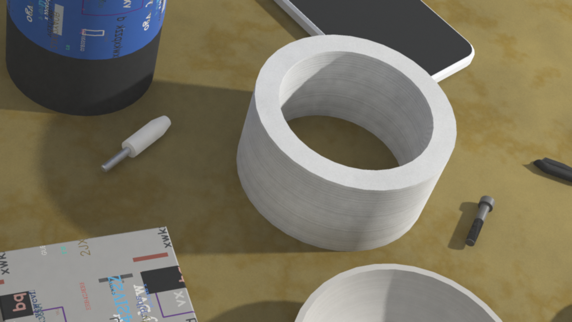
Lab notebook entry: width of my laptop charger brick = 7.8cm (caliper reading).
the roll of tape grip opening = 9.4cm.
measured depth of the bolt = 52.4cm.
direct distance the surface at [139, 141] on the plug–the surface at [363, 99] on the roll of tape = 11.9cm.
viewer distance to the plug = 50.5cm.
